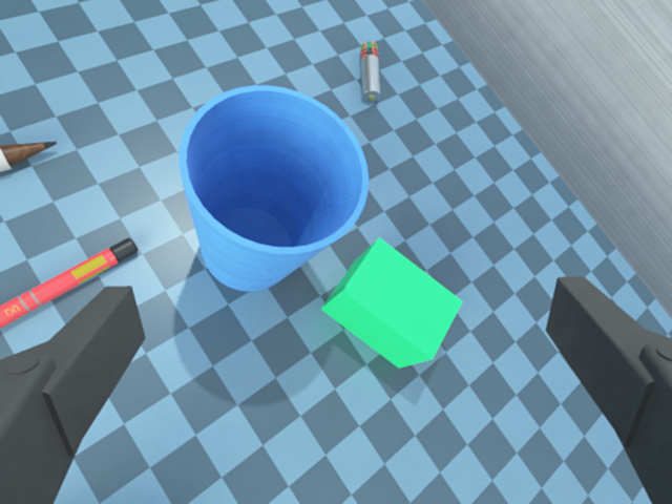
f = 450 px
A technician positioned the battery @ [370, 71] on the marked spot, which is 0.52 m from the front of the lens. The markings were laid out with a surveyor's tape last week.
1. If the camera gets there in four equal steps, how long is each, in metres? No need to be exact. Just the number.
0.13
